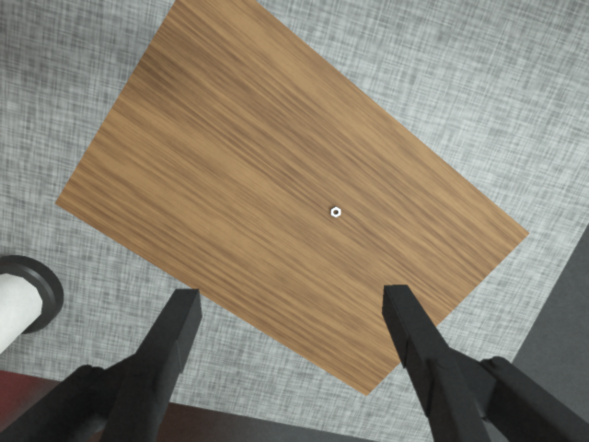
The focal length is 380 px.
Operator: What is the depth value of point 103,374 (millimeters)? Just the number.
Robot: 108
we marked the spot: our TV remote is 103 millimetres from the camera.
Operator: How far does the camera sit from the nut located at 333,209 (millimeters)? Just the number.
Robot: 411
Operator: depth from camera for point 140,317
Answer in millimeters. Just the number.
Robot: 452
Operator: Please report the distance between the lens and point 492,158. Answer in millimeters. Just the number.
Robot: 404
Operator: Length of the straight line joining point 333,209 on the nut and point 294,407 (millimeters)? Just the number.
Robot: 275
